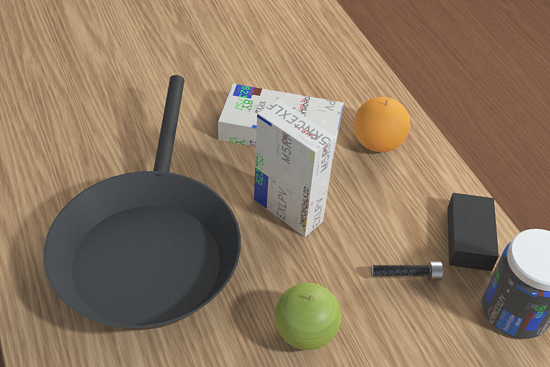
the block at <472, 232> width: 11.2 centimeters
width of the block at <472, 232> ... 11.2 centimeters
